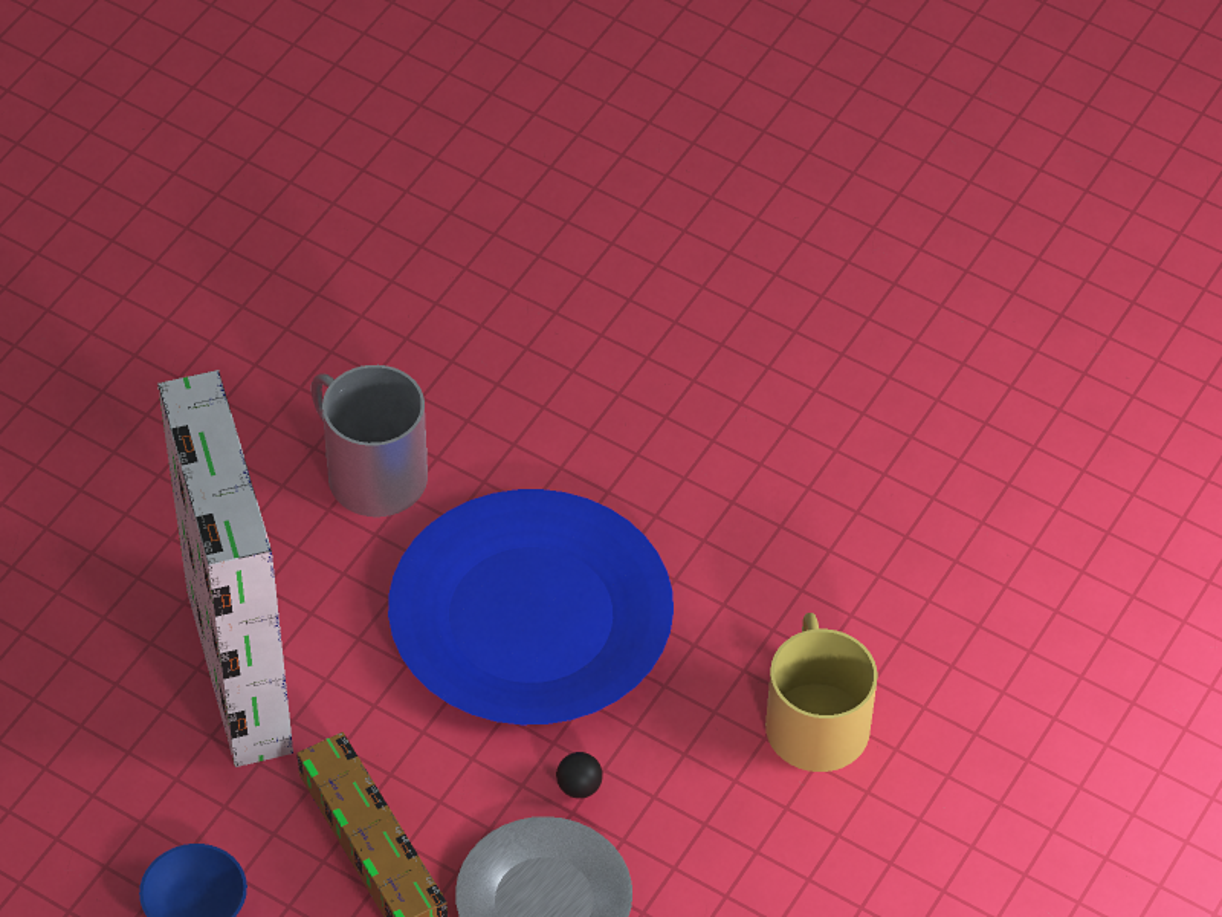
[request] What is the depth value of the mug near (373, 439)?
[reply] 10.7 feet
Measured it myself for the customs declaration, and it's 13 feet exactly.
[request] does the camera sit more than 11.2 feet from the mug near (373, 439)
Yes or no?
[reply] yes
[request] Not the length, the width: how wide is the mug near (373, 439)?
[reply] 0.4 feet
